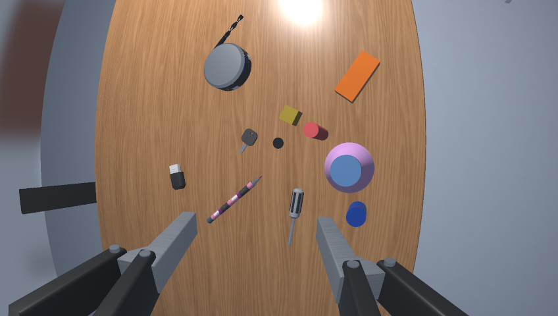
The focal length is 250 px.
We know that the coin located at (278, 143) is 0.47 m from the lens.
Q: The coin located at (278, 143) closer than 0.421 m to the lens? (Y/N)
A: N
